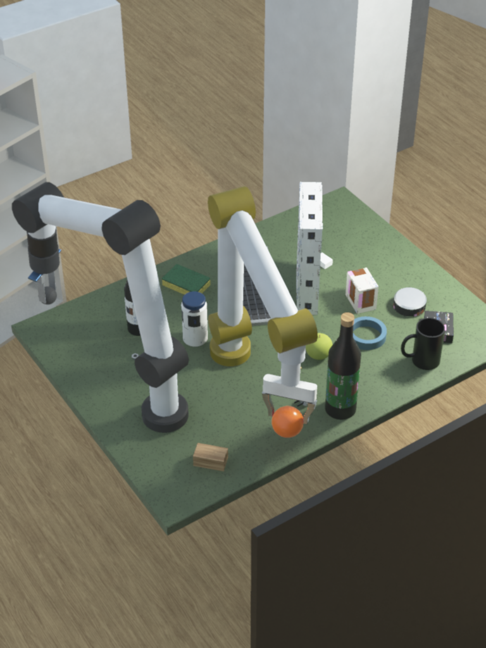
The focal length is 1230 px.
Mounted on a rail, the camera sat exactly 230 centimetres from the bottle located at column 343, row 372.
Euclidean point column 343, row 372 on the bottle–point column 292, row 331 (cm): 19
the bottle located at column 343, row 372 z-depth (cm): 230
